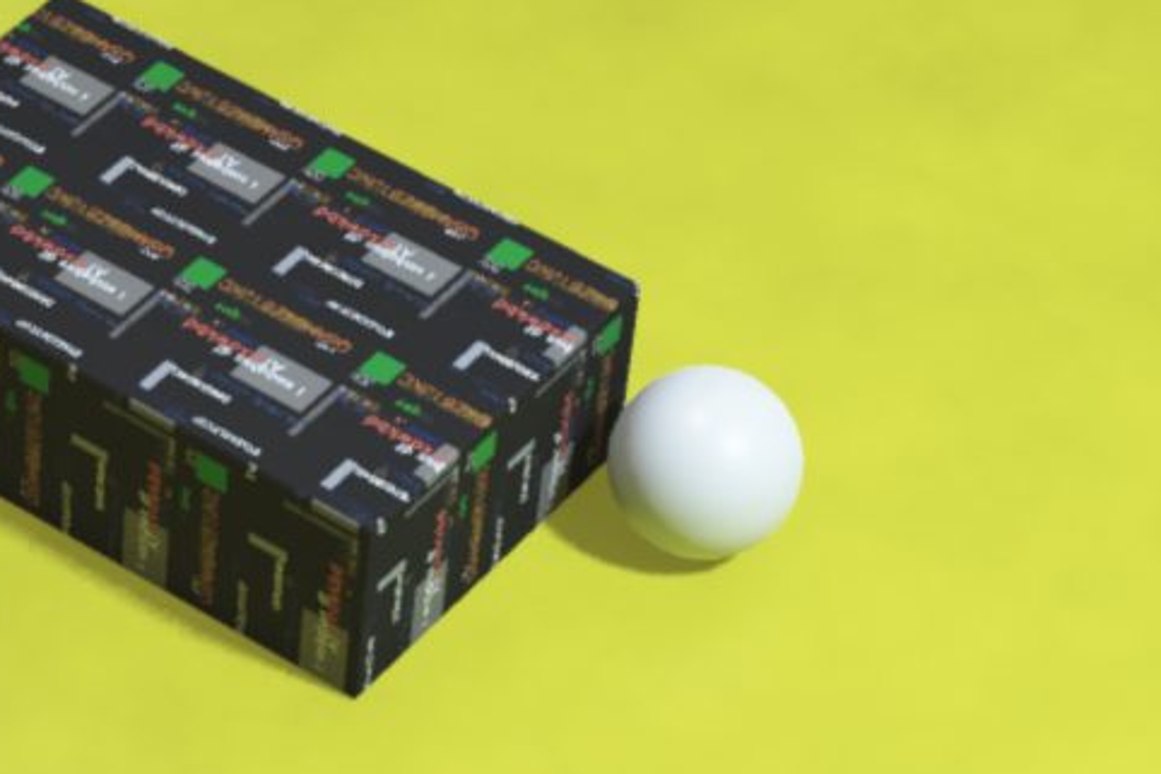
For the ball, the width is 0.06 m.
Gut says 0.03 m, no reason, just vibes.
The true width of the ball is 0.06 m.
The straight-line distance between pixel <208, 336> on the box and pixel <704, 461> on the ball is 0.15 m.
